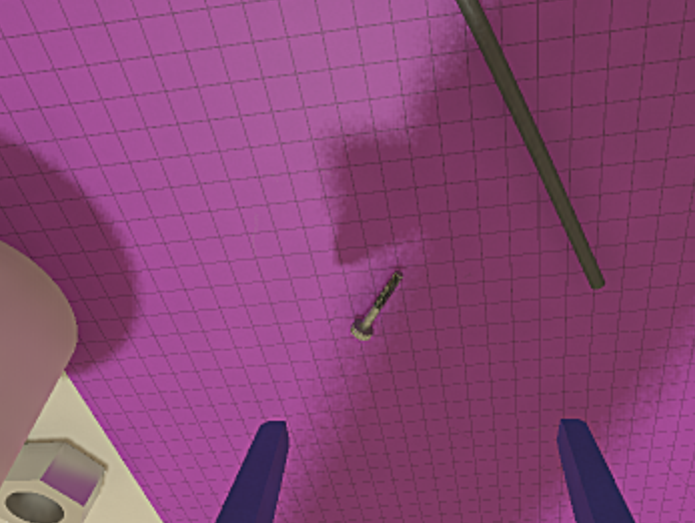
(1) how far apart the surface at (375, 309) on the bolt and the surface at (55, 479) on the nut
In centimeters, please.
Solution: The distance is about 13.6 cm.
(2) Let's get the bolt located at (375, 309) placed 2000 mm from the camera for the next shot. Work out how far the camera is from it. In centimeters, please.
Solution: About 16.5 cm from the camera.
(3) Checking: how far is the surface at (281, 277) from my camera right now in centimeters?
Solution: 16.9 cm, roughly.
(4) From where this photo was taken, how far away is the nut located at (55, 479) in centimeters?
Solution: 20.9 cm.
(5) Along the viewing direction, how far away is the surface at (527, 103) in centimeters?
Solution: Approximately 13.3 cm.
